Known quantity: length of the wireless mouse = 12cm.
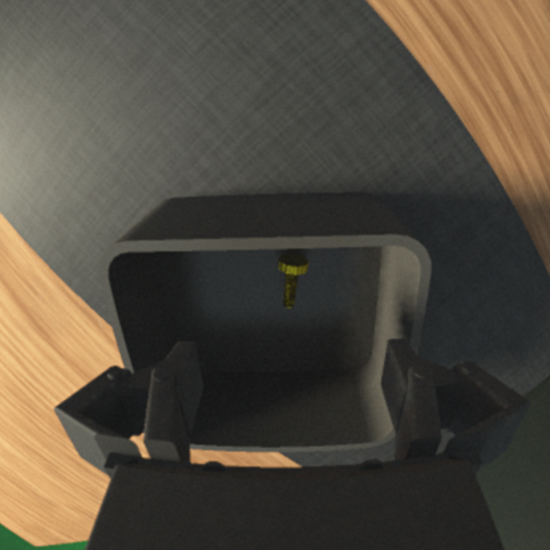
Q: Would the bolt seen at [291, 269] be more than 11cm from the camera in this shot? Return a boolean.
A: true
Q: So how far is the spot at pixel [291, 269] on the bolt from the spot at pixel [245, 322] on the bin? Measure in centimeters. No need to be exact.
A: 5
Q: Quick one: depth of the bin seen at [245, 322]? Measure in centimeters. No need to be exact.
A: 20
